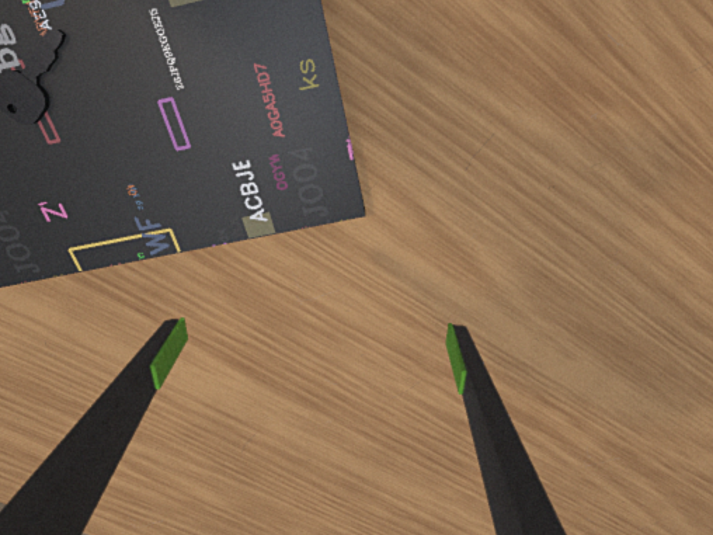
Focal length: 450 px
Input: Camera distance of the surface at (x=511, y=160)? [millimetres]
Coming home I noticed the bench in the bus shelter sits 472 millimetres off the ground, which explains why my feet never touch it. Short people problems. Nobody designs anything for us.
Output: The surface at (x=511, y=160) sits about 220 millimetres away.
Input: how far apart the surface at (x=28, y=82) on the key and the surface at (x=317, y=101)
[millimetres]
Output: It comes to 120 millimetres.
